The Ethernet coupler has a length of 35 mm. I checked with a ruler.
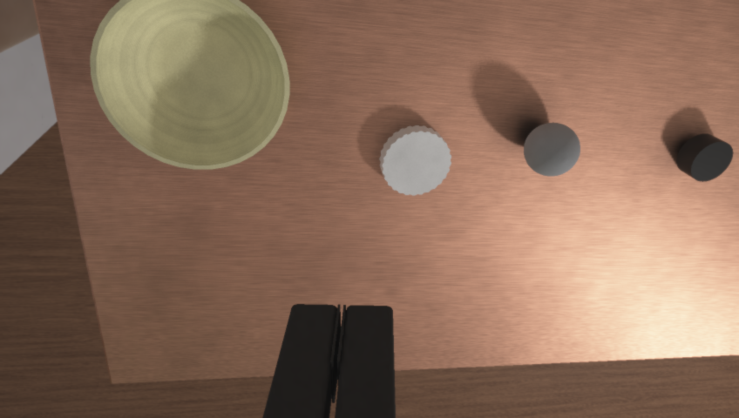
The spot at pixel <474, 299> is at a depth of 460 mm.
